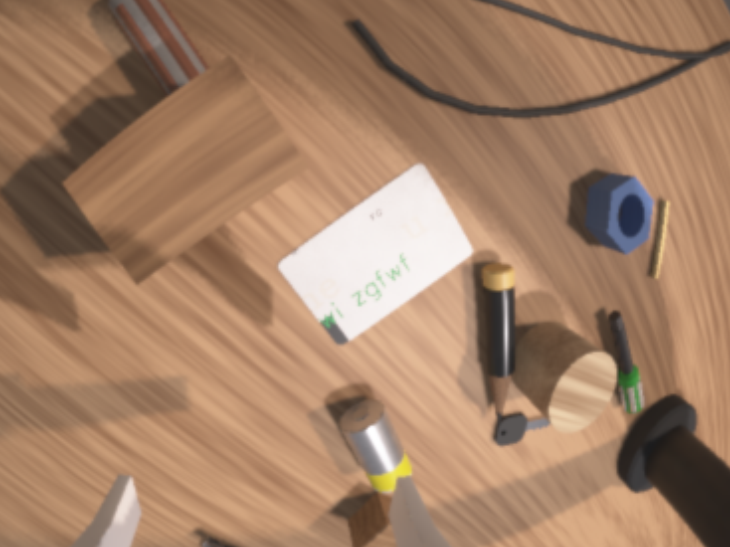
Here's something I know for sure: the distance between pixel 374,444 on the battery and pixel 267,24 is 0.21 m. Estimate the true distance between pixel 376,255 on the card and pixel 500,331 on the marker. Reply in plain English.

As the crow flies, pixel 376,255 on the card to pixel 500,331 on the marker is 0.076 m.

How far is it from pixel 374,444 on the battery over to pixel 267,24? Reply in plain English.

The direct distance between pixel 374,444 on the battery and pixel 267,24 works out to 0.21 m.

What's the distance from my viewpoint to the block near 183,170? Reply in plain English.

The block near 183,170 is at a depth of 0.118 m.

